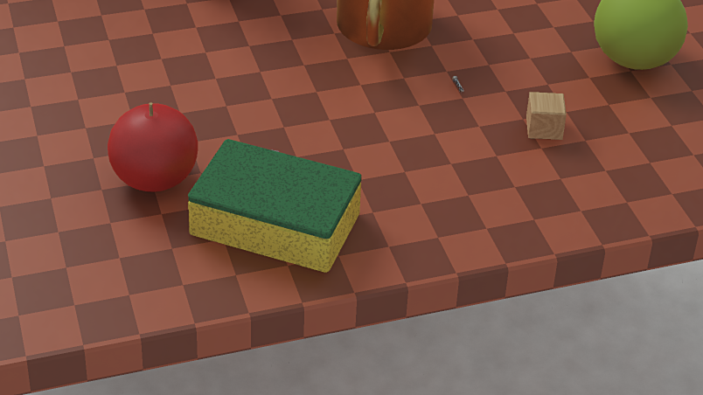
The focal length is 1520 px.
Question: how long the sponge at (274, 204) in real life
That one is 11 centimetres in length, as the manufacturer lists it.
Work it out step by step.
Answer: Real span ≈ 11.0 cm (from the question)
There's nothing to calculate: the length is 11.0 cm.
